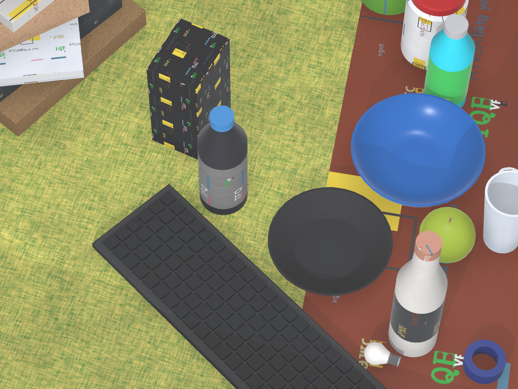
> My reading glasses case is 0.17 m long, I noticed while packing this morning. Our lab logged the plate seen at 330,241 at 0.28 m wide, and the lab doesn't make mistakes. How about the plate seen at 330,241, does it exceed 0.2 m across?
yes
